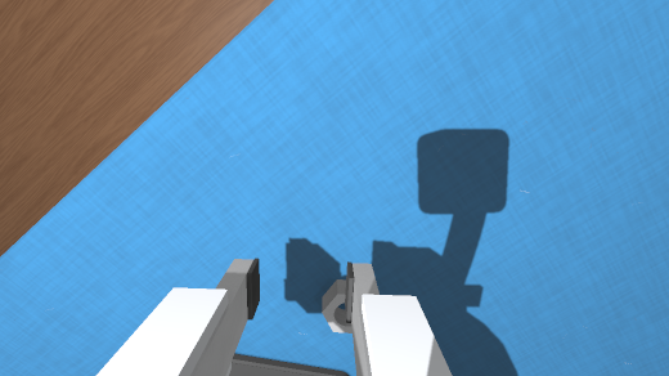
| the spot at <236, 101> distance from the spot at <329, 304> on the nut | 0.143 m |
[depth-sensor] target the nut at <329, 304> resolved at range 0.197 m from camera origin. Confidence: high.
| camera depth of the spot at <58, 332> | 0.219 m |
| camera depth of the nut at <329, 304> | 0.197 m |
